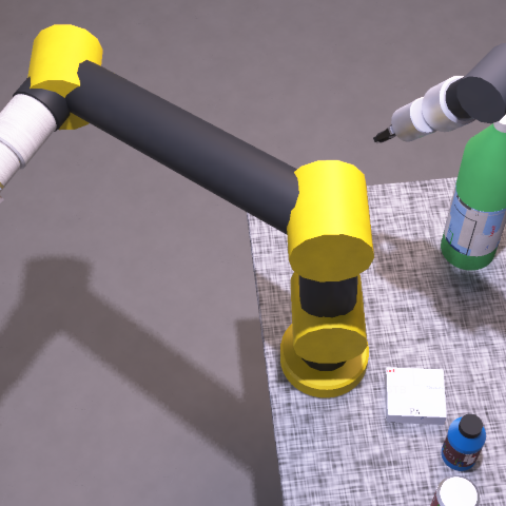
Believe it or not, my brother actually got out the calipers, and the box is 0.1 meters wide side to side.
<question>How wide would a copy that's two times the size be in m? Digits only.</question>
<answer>0.2</answer>
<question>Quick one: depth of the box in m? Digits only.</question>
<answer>1.62</answer>
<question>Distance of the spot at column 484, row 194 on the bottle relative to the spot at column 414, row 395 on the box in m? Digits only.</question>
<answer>0.37</answer>
